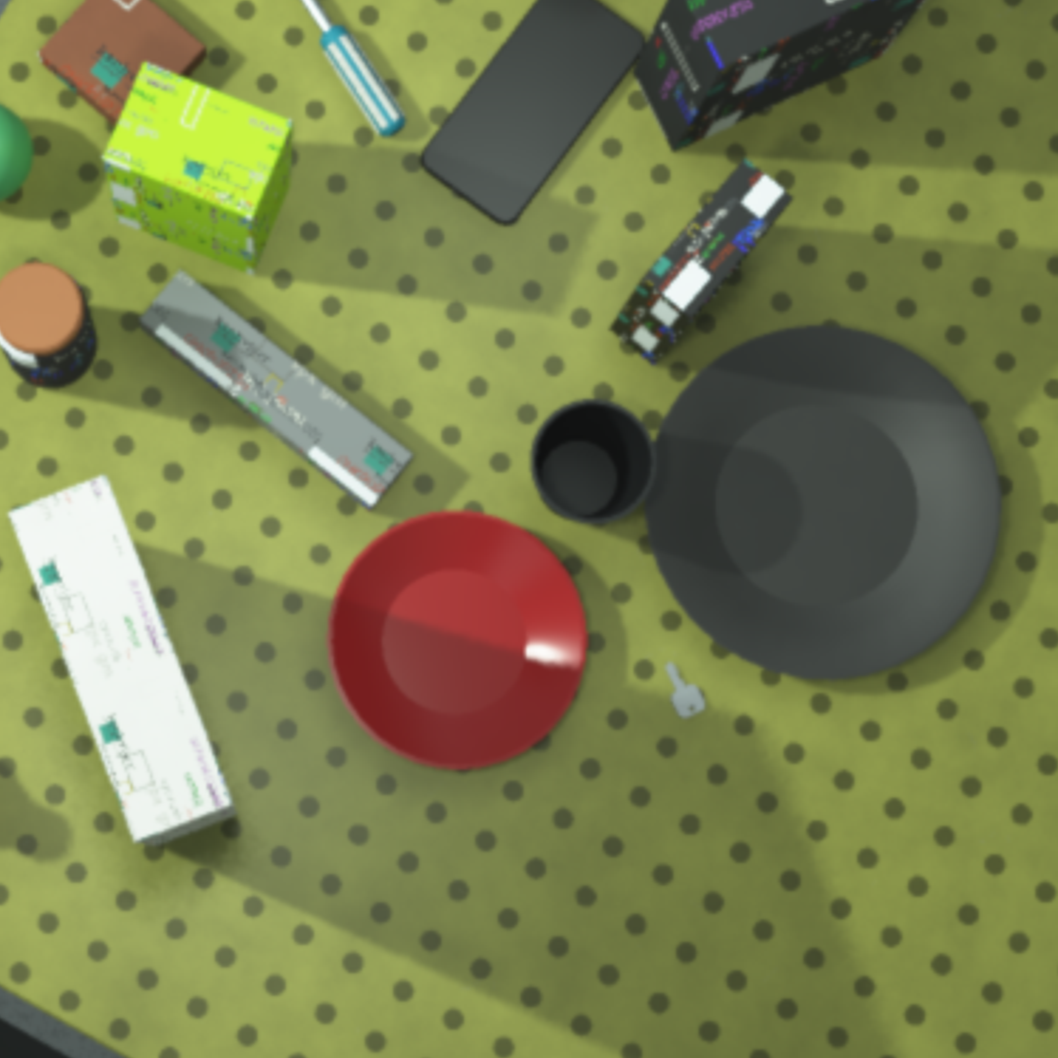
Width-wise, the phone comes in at 0.07 m.
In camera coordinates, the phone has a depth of 1.85 m.
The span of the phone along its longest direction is 0.16 m.
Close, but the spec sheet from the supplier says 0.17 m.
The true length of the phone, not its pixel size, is 0.17 m.
